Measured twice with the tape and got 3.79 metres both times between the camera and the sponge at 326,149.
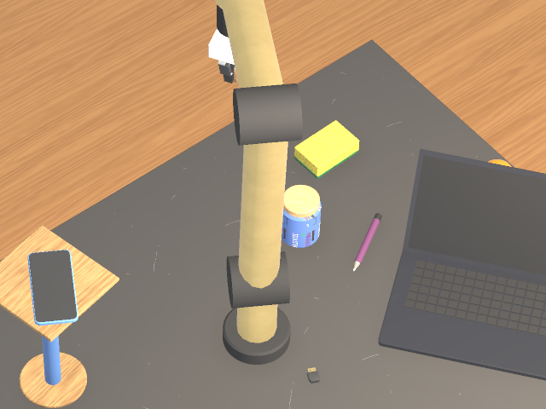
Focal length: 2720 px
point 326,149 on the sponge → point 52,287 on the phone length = 0.57 metres.
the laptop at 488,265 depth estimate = 3.68 metres.
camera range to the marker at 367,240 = 3.71 metres.
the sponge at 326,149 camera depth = 3.79 metres.
